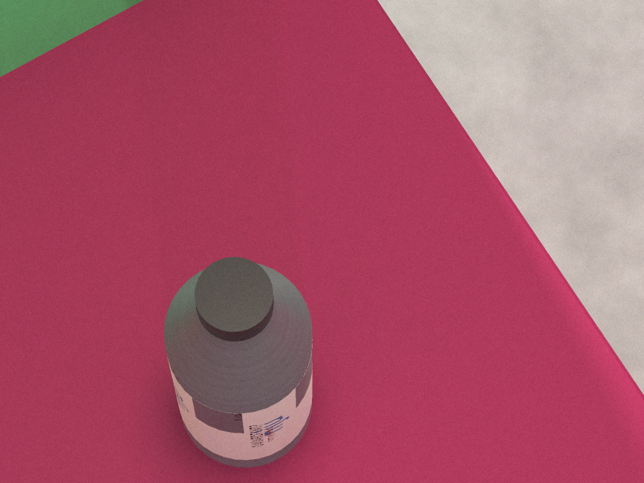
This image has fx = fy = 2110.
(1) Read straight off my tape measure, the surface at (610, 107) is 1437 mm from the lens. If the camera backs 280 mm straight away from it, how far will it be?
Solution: 1717 mm
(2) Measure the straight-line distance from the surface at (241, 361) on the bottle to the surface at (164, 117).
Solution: 183 mm
